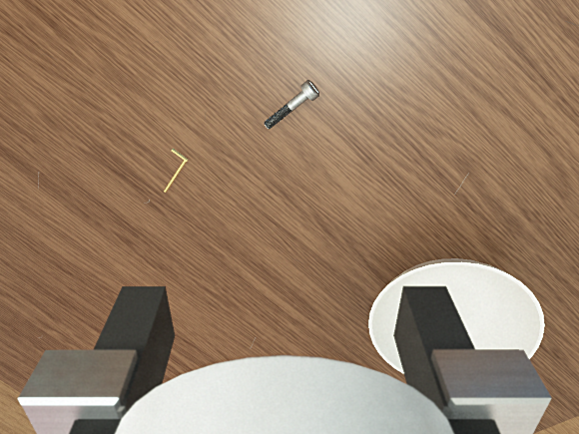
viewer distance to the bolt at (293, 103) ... 0.34 m
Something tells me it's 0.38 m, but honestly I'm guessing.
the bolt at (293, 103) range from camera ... 0.34 m
